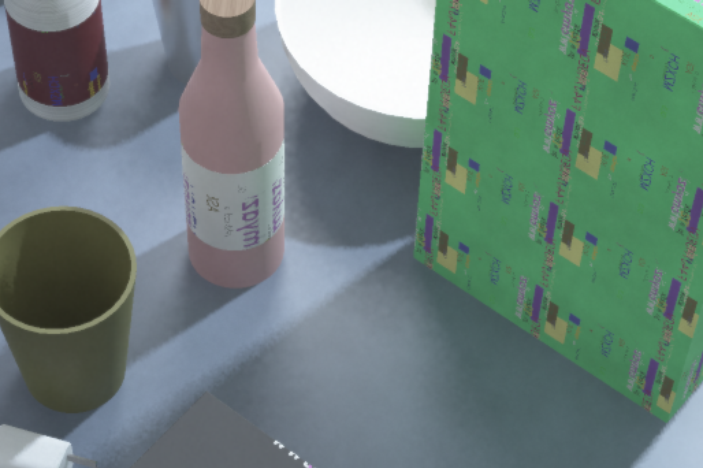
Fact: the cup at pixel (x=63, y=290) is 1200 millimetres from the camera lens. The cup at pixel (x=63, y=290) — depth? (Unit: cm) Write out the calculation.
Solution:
Depth = 120.0 cm (as stated)
So the depth is 120.0 cm.
